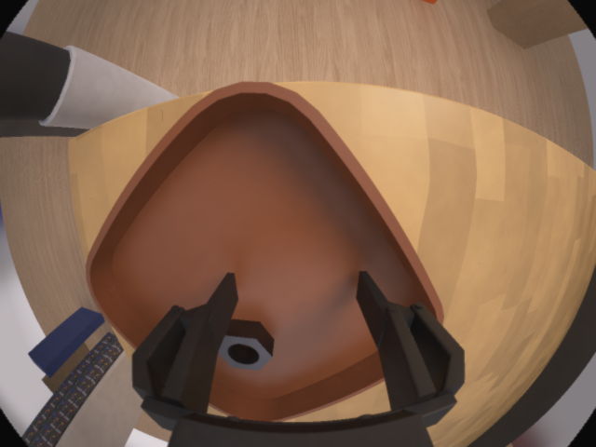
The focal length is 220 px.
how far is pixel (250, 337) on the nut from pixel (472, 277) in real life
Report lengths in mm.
199 millimetres

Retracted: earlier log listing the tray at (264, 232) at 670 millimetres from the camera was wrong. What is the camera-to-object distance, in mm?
138 millimetres

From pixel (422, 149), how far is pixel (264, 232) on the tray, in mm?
121 millimetres

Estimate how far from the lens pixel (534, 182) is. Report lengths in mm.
130 millimetres

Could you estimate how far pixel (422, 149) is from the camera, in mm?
127 millimetres

